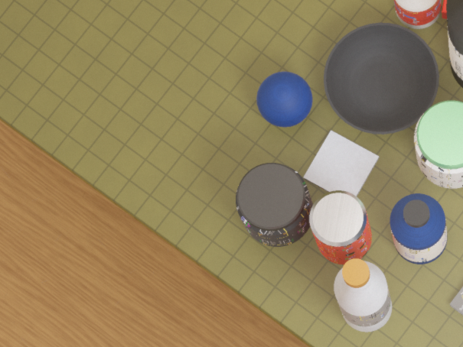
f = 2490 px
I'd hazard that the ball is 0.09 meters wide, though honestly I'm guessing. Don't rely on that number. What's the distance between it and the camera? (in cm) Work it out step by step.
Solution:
Physical span: about 6.5 cm
Endpoints: (265, 79), (304, 118)
Span in the image = sqrt((304 - 265)^2 + (118 - 79)^2) = 55 px
Distance = focal length * physical span / span in the image = 2490 * 6.5 / 55 = 294.3 cm
